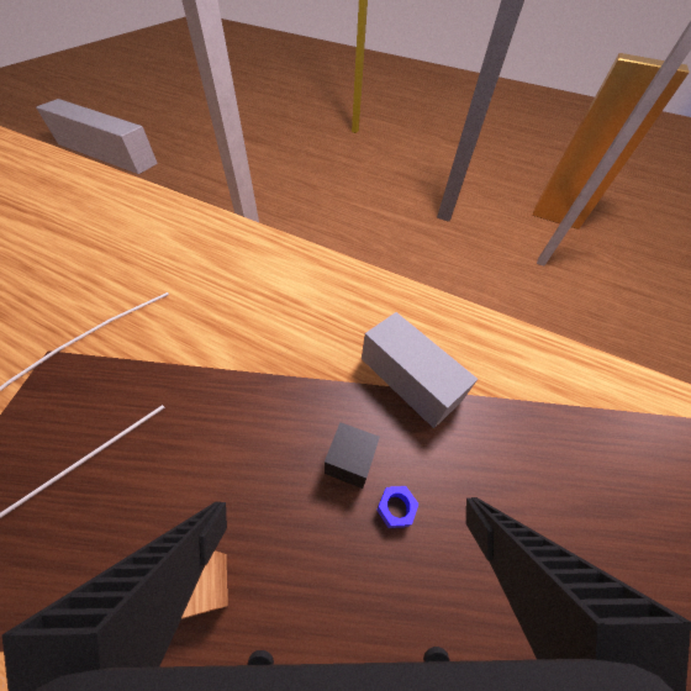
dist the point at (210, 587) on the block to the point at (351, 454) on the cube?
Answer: 11.6 cm.
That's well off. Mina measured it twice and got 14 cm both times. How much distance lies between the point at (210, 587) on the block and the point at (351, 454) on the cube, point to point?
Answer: 14 cm.
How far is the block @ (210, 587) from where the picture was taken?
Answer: 24.3 cm.
